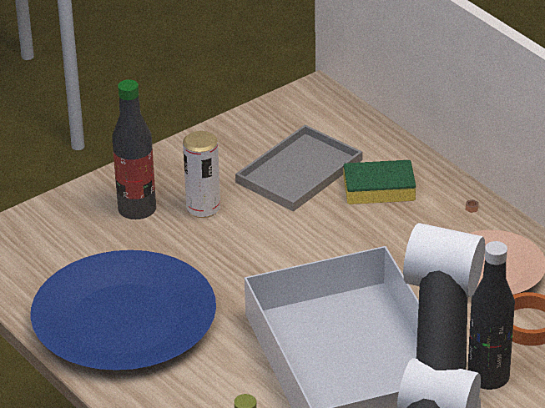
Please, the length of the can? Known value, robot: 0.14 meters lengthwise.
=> 0.14 meters.
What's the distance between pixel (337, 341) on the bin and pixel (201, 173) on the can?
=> Straight line: 0.37 meters.
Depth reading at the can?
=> Depth: 3.26 meters.
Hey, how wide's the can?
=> 0.05 meters wide.
